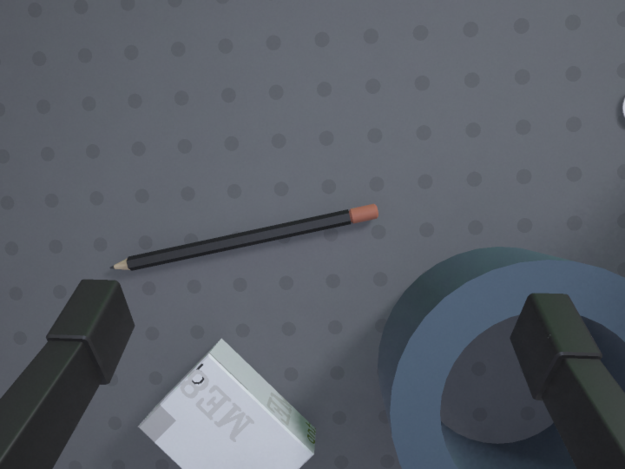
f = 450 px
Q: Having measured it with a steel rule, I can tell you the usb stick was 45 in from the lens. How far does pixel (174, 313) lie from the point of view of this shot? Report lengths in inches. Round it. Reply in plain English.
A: Roughly 9 in.
